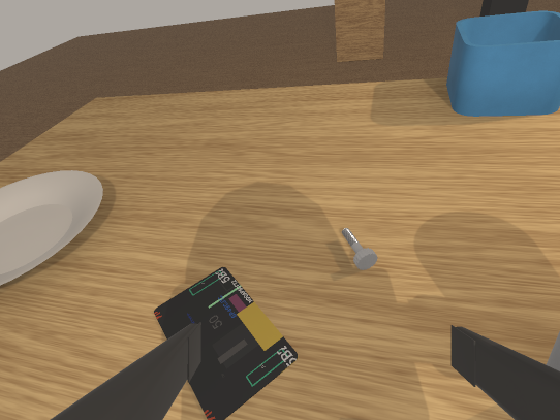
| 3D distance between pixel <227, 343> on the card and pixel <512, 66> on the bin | 333 millimeters |
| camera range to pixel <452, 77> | 372 millimeters |
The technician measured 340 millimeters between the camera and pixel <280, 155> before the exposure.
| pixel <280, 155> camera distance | 340 millimeters |
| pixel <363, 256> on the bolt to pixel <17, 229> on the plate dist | 302 millimeters |
